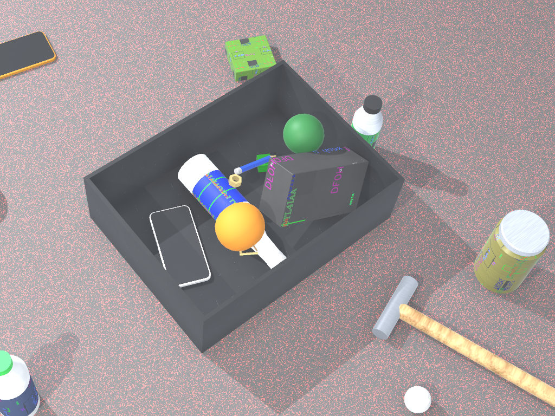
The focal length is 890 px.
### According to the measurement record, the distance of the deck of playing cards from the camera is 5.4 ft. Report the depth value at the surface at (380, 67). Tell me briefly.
About 5.5 ft from the camera.

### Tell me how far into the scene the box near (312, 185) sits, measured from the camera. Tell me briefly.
4.5 ft or so.

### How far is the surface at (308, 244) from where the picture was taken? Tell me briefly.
It's about 4.4 ft away.

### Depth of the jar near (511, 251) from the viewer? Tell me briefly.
It's 4.4 ft away.

